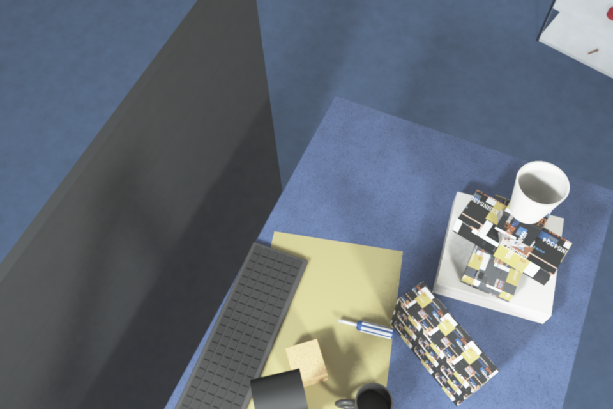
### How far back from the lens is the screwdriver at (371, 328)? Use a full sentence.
The camera sees the screwdriver at (371, 328) at a depth of 121 centimeters.

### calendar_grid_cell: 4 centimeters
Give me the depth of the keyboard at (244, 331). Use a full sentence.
The range from the camera to the keyboard at (244, 331) is 122 centimeters.

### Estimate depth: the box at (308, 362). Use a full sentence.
The box at (308, 362) has a depth from the camera of 114 centimeters.

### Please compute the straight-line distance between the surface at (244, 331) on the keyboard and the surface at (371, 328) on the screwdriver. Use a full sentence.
Taking depth into account, the surface at (244, 331) on the keyboard and the surface at (371, 328) on the screwdriver are 26 centimeters apart.

